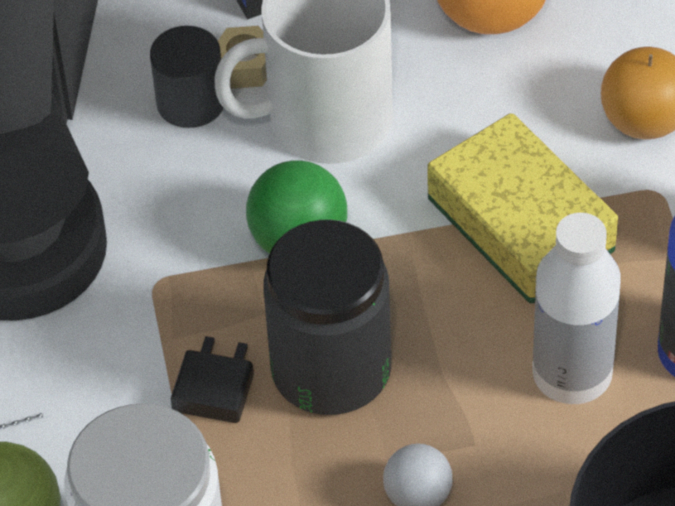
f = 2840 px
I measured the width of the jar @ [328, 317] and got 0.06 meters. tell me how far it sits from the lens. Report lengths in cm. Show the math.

Actual size ≈ 6.0 cm (as stated)
Edges: (266, 319), (389, 315)
Size in the image = √((389 − 266)² + (319 − 315)²) = 123 px
Depth = focal length × actual size / size in the image = 2840 × 6.0 / 123 = 138.5 cm
